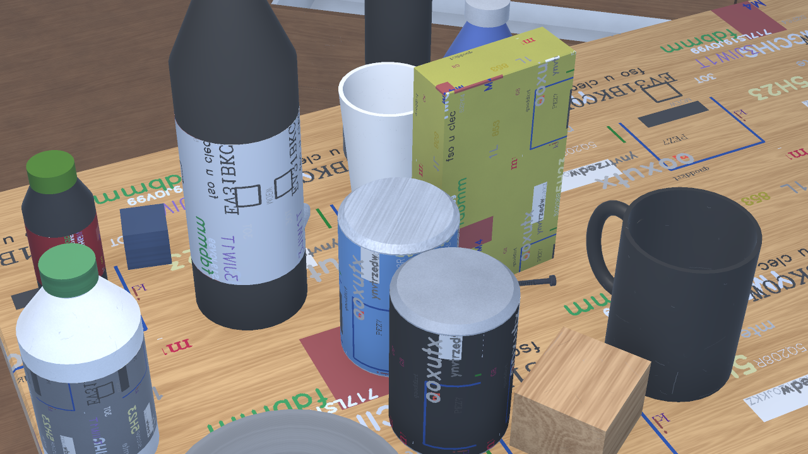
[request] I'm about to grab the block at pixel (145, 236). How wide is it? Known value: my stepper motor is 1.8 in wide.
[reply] 1.2 in
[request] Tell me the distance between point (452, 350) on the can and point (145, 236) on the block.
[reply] 10.9 in
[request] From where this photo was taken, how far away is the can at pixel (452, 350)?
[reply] 28.5 in
